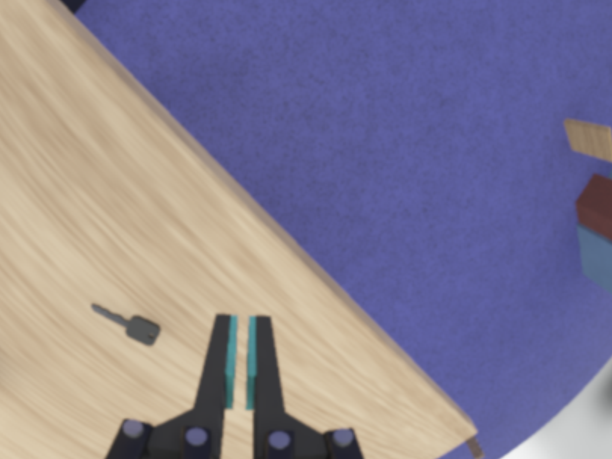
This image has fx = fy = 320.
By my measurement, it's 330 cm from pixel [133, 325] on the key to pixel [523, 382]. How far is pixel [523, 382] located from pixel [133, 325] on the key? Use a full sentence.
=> From pixel [133, 325] on the key to pixel [523, 382] it is 330 cm.
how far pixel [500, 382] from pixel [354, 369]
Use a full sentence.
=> In the real scene, pixel [500, 382] and pixel [354, 369] are separated by 272.4 cm, point to point.
